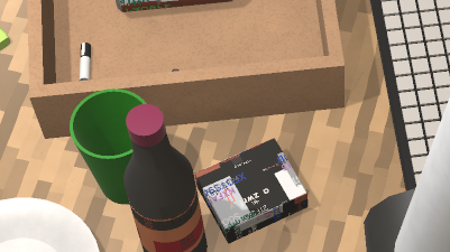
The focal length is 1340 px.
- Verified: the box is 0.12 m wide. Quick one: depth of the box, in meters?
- In camera coordinates, the box has a depth of 1.73 m.
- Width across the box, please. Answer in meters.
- Measured across, the box comes to 0.12 m.
